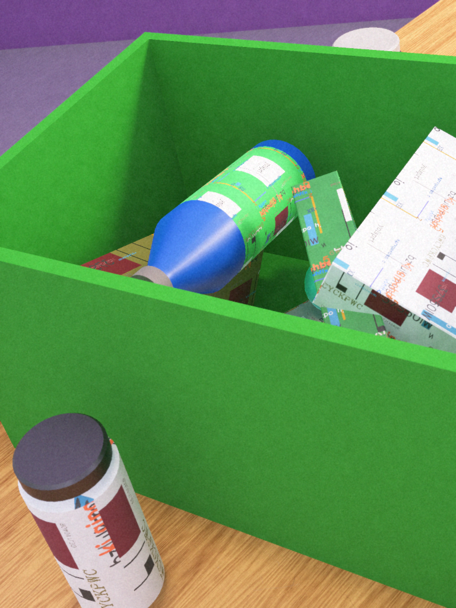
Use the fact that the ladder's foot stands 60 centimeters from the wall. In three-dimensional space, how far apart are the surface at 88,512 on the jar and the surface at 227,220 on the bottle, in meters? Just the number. 0.225
